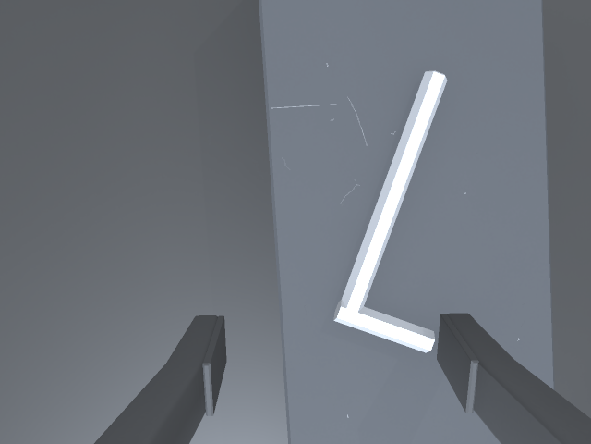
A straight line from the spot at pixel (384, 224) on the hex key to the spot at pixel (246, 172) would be 5 cm long.
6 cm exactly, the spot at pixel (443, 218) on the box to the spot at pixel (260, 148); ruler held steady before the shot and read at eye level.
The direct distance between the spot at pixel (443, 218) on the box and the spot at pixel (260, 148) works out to 6 cm.
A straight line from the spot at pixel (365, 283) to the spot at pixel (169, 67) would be 9 cm long.
